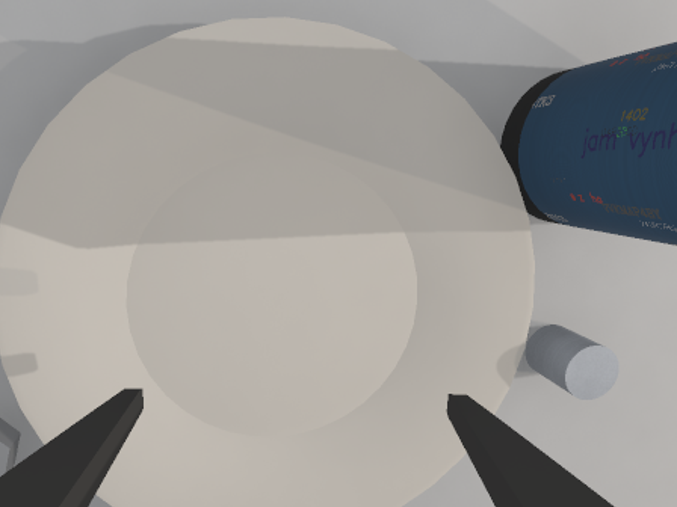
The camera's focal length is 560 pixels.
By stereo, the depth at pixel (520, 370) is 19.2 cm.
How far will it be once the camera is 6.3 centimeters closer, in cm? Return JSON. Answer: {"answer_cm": 12.9}
